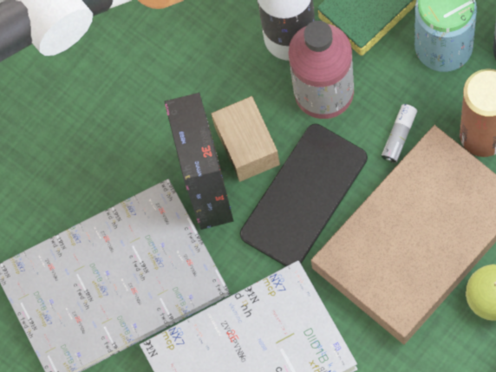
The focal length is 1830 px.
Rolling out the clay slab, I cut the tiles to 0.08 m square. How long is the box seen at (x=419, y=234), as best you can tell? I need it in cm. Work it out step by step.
Depth ≈ 198.8 cm
Edges: (356, 303), (481, 163)
Size in pixels = √((481 − 356)² + (303 − 163)²) = 188 px
Physical size = depth × size in pixels / focal length = 198.8 × 188 / 1830 = 20.4 cm
